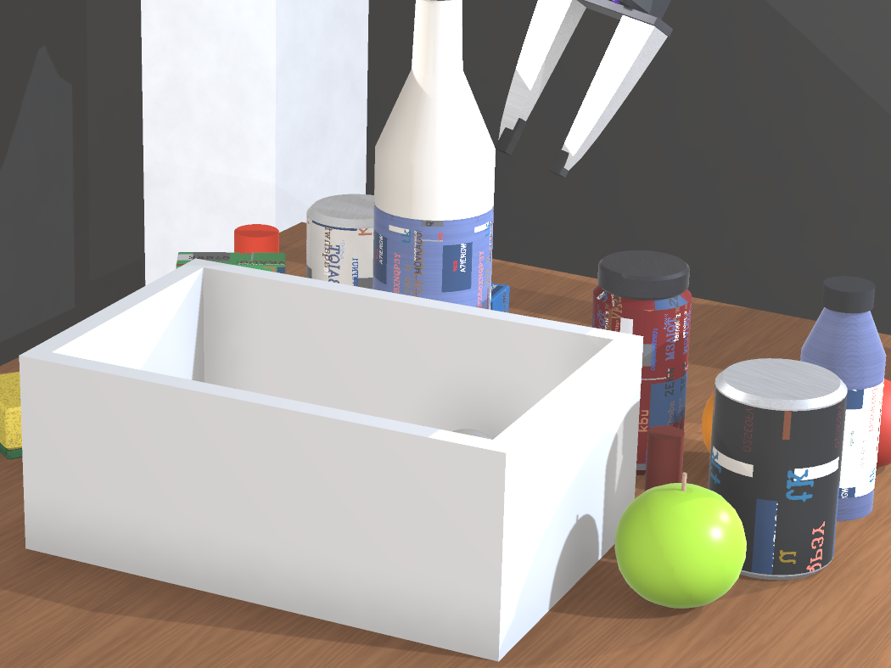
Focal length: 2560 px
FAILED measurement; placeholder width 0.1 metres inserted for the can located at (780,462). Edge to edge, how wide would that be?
Around 0.07 metres.

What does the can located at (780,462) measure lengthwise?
Around 0.13 metres.

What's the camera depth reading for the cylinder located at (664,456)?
Around 1.53 metres.

